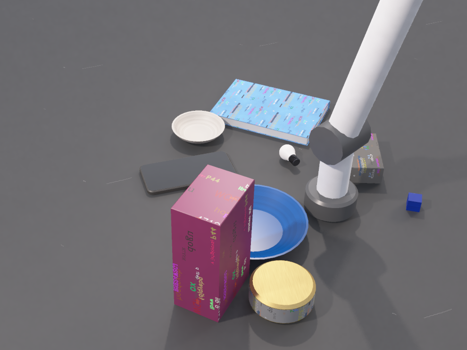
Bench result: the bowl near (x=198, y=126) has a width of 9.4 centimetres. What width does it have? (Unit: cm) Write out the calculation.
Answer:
Actual size = 9.4 cm, as given
There's nothing to calculate: the width is 9.4 cm.
